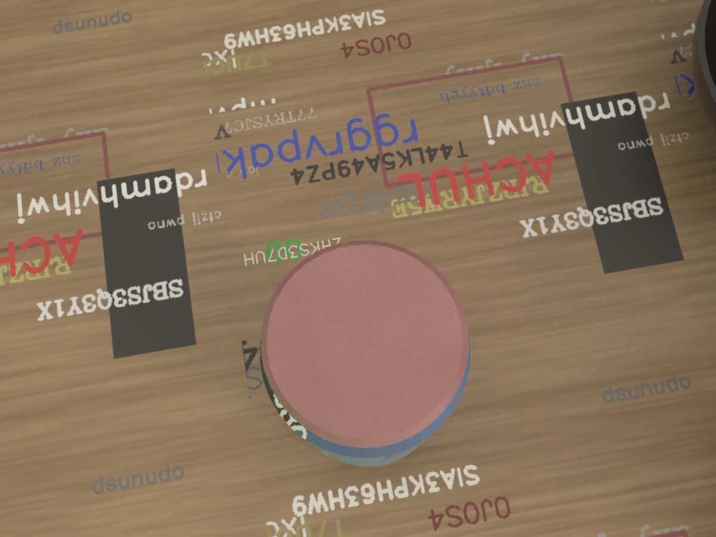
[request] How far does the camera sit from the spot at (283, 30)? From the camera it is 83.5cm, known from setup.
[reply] 83.5cm
